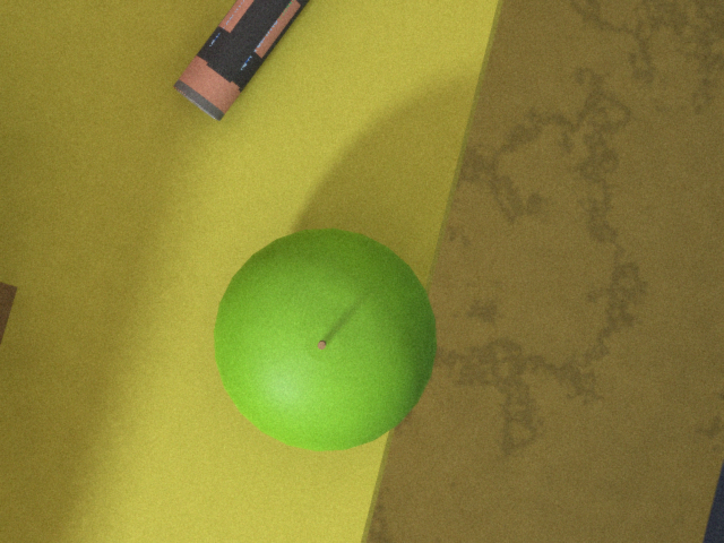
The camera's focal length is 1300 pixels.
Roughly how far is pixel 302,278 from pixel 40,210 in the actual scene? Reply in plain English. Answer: The vector from pixel 302,278 to pixel 40,210 has a length of 0.123 meters.
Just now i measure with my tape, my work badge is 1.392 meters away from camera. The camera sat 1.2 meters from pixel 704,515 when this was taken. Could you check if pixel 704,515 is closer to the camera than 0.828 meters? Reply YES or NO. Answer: NO
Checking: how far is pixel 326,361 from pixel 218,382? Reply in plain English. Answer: Measured in 3D, the distance from pixel 326,361 to pixel 218,382 is 0.082 meters.
